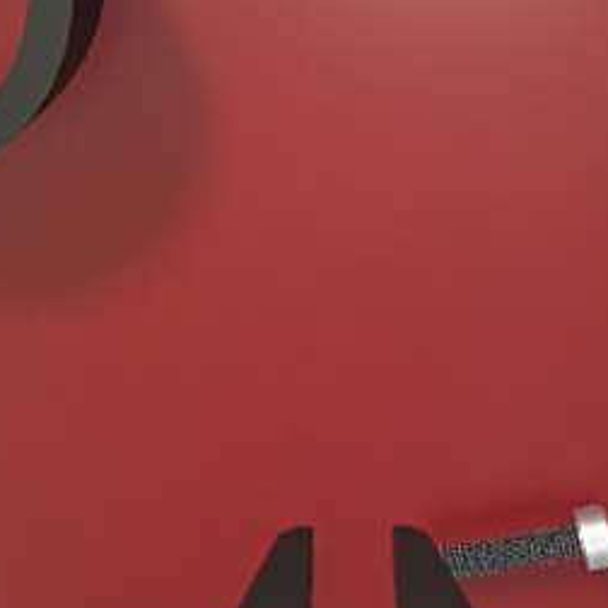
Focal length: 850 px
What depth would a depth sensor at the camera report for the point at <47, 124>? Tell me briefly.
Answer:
Estimated at 18.7 cm.
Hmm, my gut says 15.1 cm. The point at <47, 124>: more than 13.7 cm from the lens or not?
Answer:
yes
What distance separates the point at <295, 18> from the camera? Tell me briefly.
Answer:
17.3 cm or so.
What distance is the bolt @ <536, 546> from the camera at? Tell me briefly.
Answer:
That's 22.9 cm.
